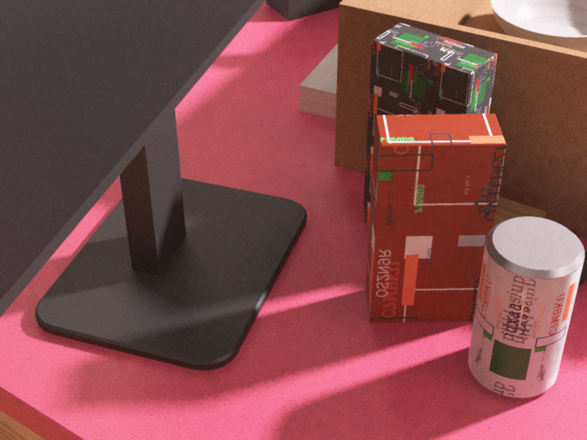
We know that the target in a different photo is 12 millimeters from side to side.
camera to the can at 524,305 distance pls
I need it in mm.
653
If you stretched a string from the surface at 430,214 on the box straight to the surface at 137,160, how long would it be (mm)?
224
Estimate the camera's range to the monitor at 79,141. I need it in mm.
610
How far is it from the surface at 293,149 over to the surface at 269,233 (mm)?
150
